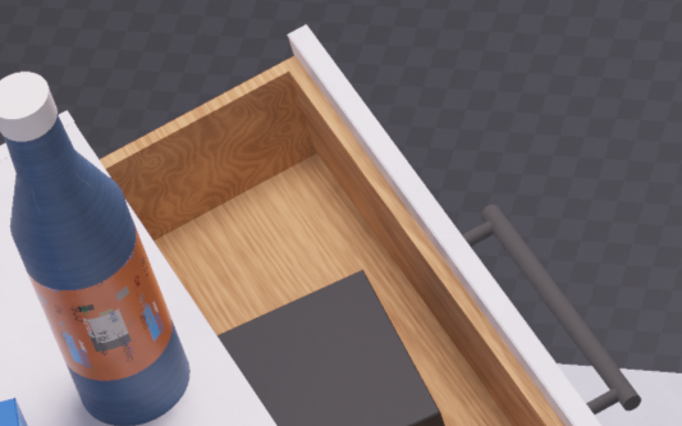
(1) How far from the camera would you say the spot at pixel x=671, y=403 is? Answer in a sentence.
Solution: The camera sees the spot at pixel x=671, y=403 at a depth of 3.1 meters.
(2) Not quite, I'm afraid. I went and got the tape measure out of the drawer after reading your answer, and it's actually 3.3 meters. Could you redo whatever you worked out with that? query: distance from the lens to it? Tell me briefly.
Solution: The spot at pixel x=671, y=403 sits 3.3 meters from the camera.
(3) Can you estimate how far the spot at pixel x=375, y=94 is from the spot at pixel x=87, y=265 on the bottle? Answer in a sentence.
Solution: From the spot at pixel x=87, y=265 on the bottle to the spot at pixel x=375, y=94 it is 2.2 meters.
